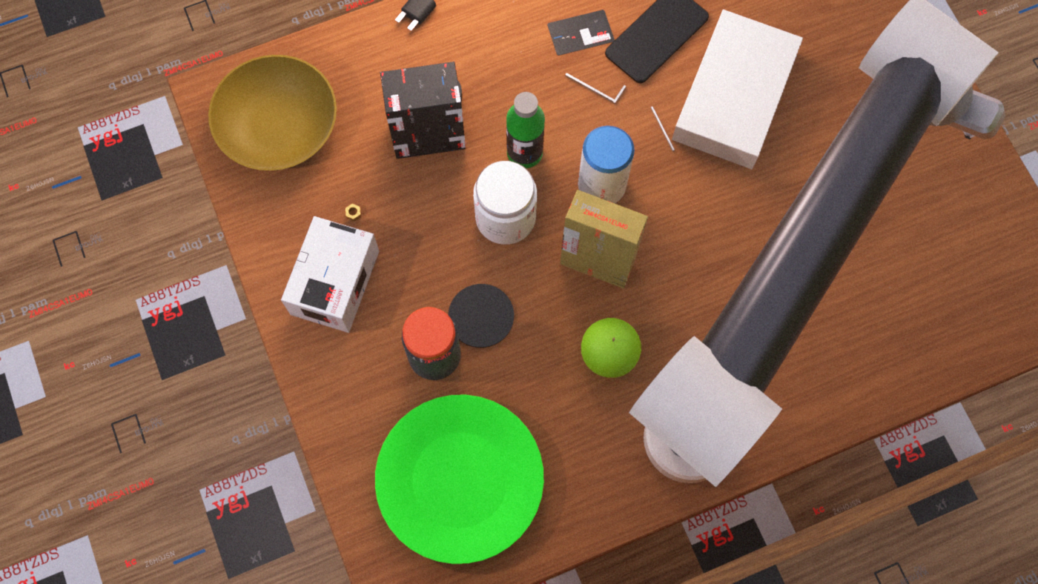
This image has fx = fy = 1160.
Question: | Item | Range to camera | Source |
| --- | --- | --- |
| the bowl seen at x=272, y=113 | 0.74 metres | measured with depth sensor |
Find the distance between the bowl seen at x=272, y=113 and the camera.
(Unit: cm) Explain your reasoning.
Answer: Distance = 74.0 cm (given)
There's nothing to calculate: the depth is 74.0 cm.
